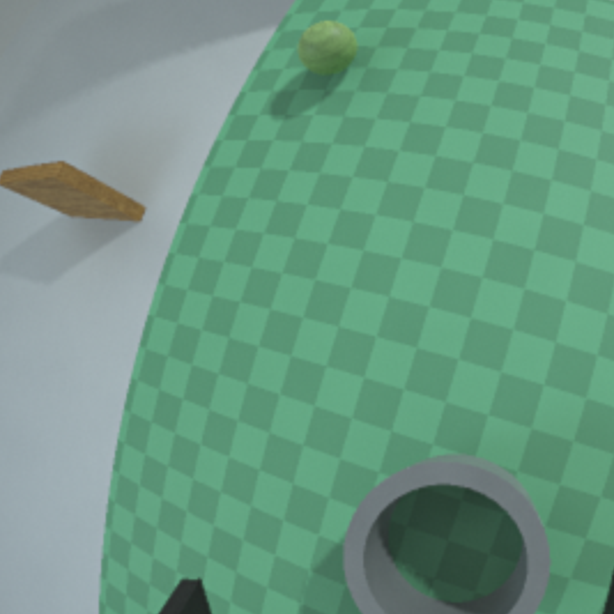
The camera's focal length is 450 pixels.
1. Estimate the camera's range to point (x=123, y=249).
153.8 centimeters
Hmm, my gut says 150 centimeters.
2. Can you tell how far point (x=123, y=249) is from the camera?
153.8 centimeters
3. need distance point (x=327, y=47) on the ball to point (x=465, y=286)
19.5 centimeters
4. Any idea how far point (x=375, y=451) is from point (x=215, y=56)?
183 centimeters
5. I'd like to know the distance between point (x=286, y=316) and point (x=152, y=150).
157.6 centimeters
